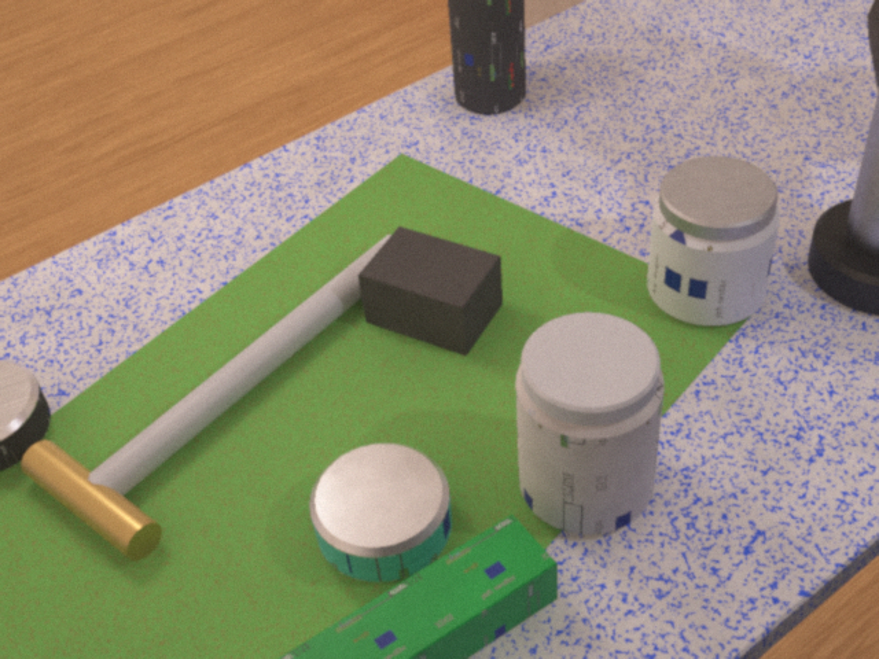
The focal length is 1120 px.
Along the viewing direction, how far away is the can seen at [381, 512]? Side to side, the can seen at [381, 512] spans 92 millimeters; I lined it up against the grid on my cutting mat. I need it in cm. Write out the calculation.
Physical size ≈ 9.2 cm (from the question)
Endpoints: (311, 512), (451, 512)
Apparent size = 451 − 311 = 140 px
Depth = focal length × physical size ÷ apparent size = 1120 × 9.2 ÷ 140 = 73.6 cm
